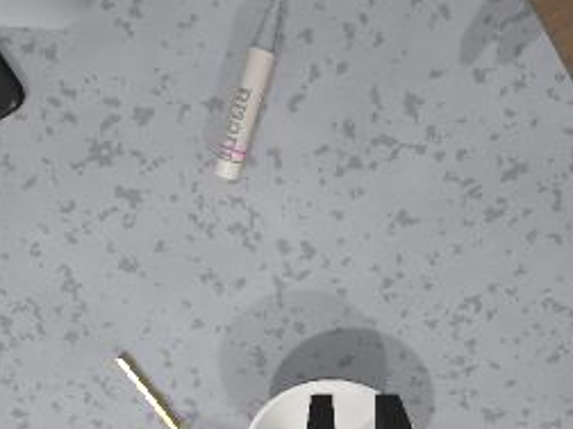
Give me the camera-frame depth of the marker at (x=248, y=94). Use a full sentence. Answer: In camera coordinates, the marker at (x=248, y=94) has a depth of 0.218 metres.
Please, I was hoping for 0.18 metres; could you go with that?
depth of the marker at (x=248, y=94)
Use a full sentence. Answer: In camera coordinates, the marker at (x=248, y=94) has a depth of 0.218 metres.
